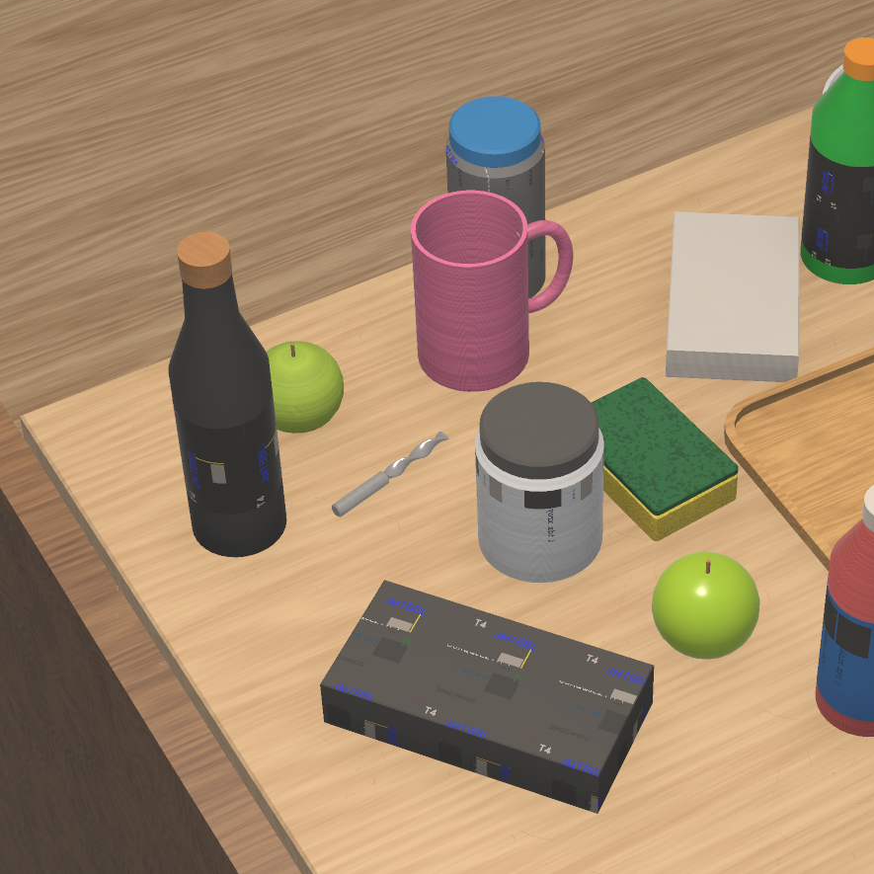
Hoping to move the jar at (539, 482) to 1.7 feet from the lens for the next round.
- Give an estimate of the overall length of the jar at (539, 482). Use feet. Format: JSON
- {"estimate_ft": 0.4}
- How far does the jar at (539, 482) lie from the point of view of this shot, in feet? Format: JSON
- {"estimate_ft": 5.1}
